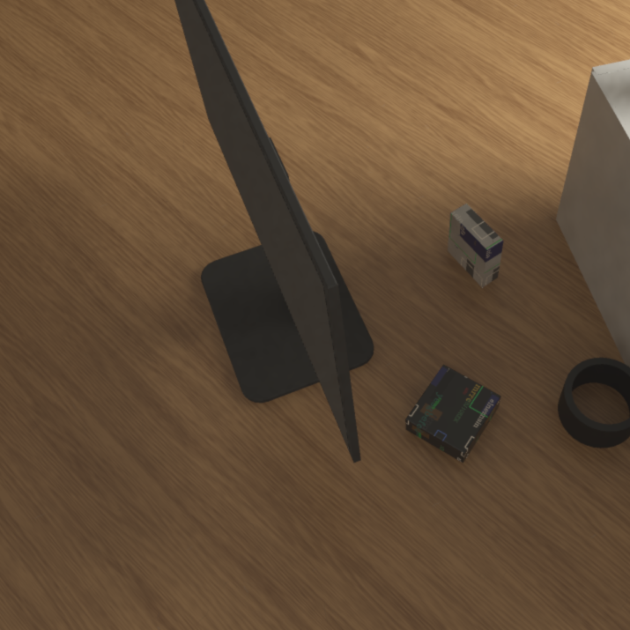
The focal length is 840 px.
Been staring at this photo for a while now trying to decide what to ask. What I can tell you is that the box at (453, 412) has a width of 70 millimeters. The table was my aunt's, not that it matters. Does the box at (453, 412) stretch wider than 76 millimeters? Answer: nope
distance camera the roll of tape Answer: Measured from the camera, the roll of tape is 871 millimeters away.
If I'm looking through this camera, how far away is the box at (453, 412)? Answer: The distance from the camera to the box at (453, 412) is 839 millimeters.
